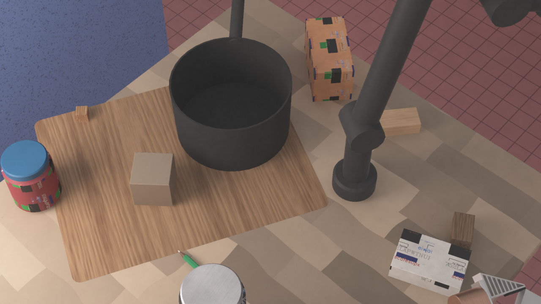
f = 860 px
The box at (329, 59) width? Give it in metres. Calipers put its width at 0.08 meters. 0.08 meters
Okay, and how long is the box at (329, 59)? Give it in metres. 0.15 meters
